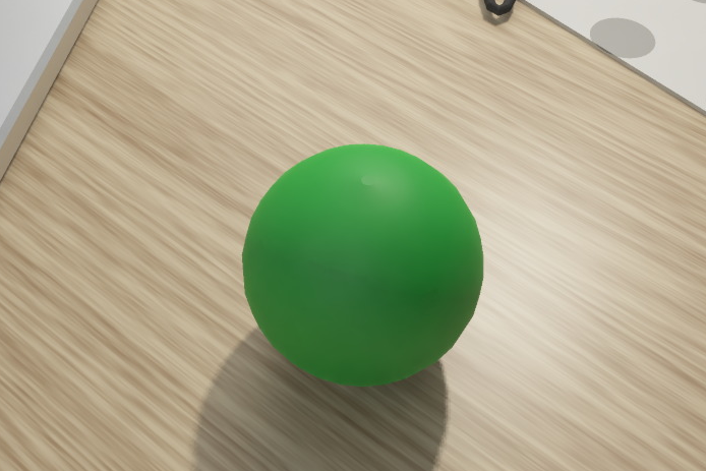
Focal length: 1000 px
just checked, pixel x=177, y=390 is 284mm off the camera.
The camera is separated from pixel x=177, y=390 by 284mm.
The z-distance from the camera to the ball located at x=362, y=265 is 241mm.
